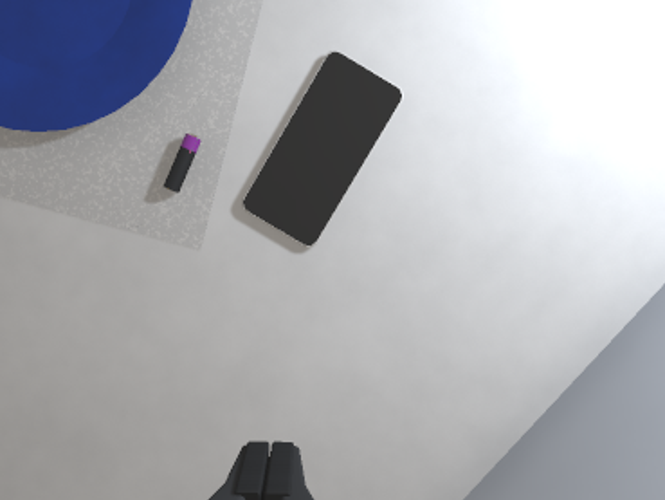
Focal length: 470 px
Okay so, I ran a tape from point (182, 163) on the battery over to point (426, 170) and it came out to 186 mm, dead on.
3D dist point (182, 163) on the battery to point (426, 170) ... 186 mm
